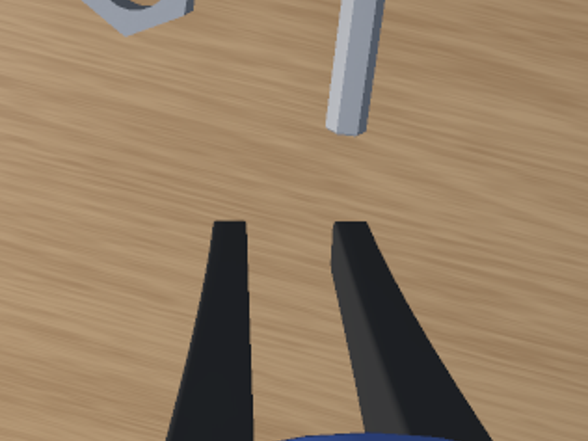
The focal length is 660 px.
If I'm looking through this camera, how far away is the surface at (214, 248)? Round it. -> 11 cm
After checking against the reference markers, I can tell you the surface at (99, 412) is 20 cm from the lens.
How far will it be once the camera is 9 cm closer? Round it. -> 11 cm
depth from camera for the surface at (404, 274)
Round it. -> 18 cm
